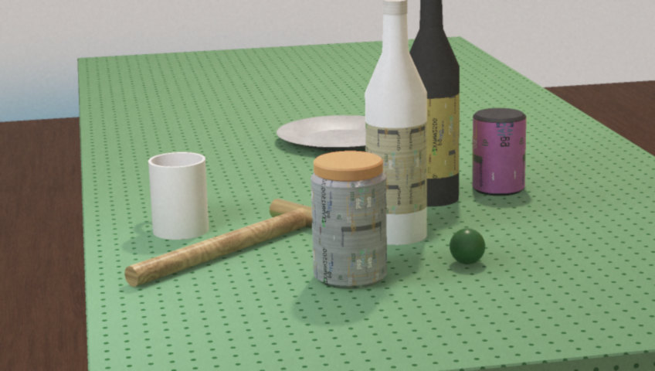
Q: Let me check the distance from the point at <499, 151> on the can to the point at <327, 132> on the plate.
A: around 0.44 m
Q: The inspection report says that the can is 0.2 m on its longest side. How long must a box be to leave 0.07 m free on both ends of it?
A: 0.34 m
